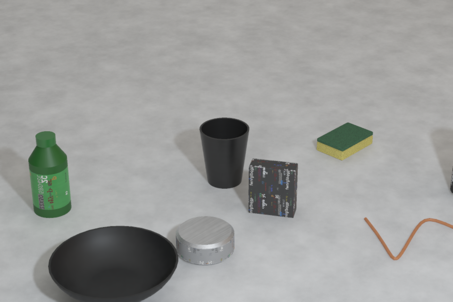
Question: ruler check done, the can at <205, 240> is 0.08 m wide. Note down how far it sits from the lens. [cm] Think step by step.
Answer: True span ≈ 8.0 cm, as given
Opposite edges: (176, 240), (234, 240)
Span in the image = 234 − 176 = 58 px
Focal length ≈ 990 px
Distance = focal length × true span ÷ span in the image = 990 × 8.0 ÷ 58 = 136.6 cm
